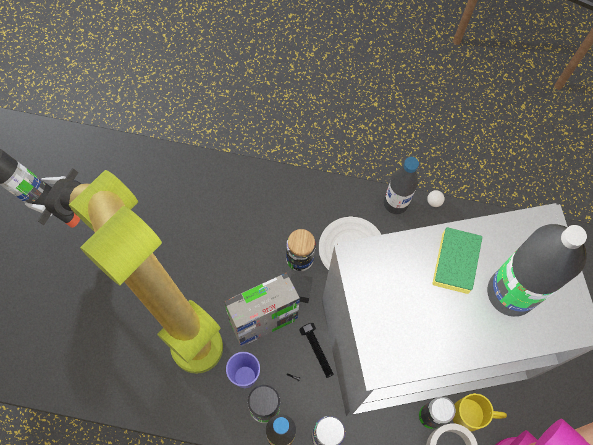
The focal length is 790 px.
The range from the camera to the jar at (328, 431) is 62 in.
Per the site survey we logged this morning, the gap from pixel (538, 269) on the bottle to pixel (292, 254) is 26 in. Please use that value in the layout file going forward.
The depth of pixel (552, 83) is 105 in.
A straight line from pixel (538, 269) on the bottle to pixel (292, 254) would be 26 in long.
